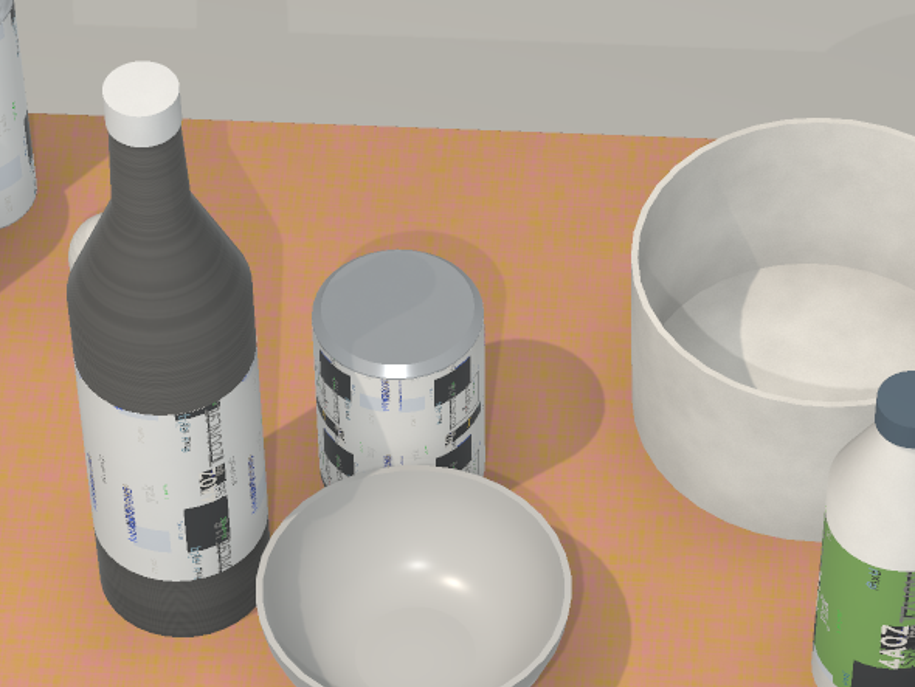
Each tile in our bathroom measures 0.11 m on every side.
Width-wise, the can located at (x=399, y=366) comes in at 0.07 m.
